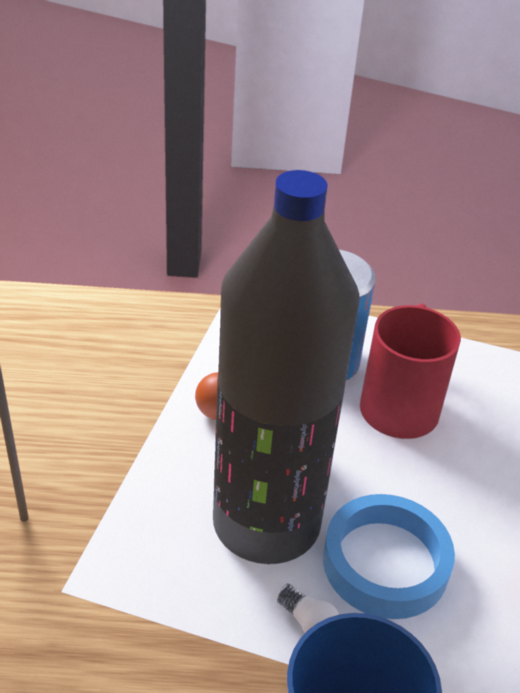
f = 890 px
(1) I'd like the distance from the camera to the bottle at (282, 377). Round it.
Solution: Around 22 inches.
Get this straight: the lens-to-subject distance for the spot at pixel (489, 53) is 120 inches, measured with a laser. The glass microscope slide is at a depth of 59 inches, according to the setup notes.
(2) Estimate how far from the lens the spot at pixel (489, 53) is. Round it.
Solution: 120 inches.
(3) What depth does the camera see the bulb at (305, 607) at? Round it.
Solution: Around 25 inches.
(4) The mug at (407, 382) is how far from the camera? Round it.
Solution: Around 29 inches.
